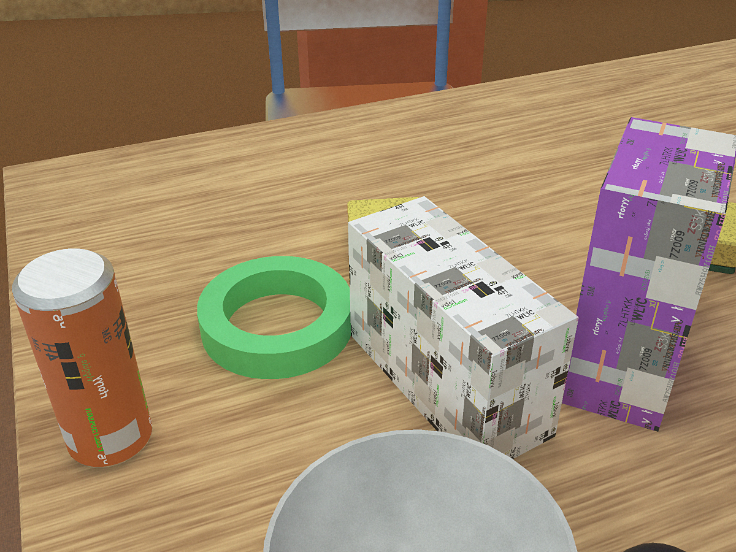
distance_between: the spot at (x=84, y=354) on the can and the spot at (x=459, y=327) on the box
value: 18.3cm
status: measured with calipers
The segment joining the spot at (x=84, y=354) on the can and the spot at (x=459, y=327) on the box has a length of 18.3cm.
